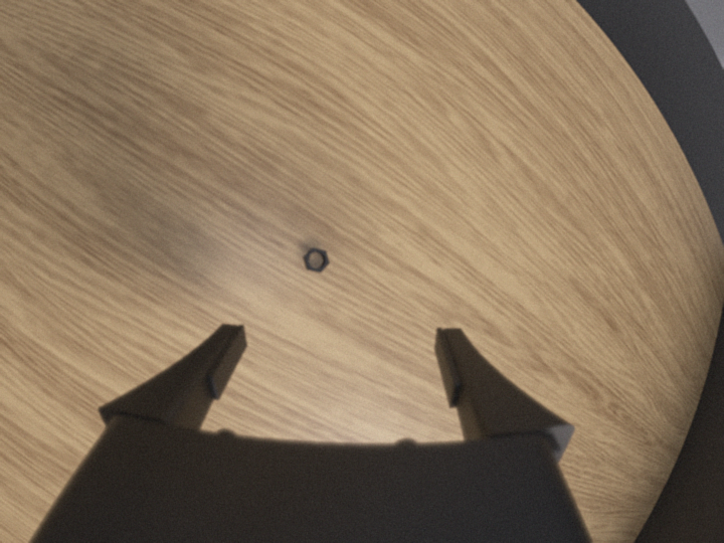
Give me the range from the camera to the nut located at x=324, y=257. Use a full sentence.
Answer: The camera sees the nut located at x=324, y=257 at a depth of 15.3 centimeters.
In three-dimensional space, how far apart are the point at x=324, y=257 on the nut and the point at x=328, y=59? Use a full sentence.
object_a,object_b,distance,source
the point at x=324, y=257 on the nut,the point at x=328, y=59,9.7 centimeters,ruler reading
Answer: Measured point to point, the point at x=324, y=257 on the nut and the point at x=328, y=59 are 9.7 centimeters apart.
